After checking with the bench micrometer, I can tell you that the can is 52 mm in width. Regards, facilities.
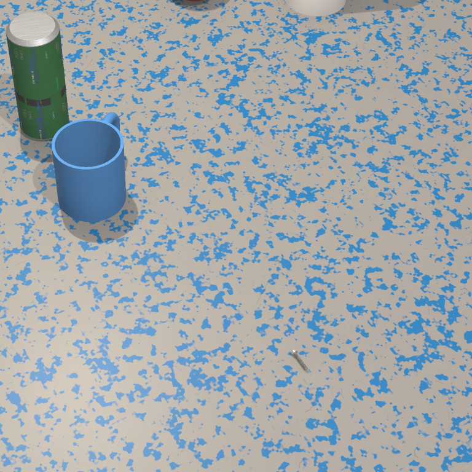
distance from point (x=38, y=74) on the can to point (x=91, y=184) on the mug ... 134 mm
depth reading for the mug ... 973 mm
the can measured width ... 52 mm
